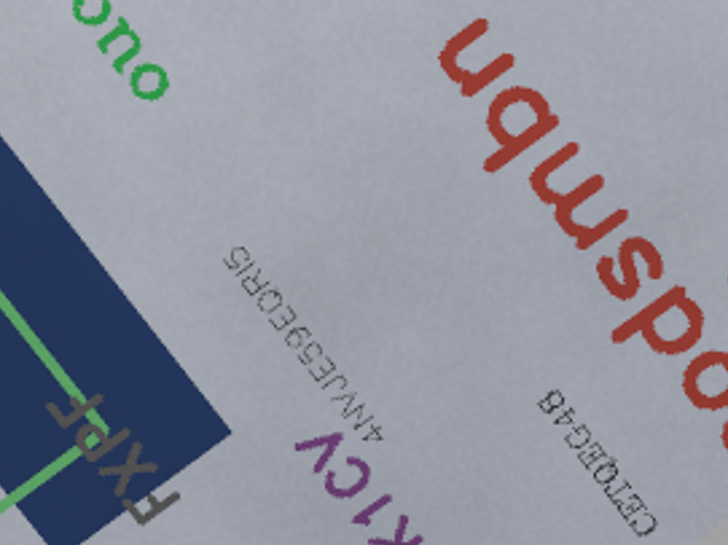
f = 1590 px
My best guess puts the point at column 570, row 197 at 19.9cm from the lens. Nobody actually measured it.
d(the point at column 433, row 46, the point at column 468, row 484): 5cm
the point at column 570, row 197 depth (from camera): 17.5cm
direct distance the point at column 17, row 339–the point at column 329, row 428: 3.7cm
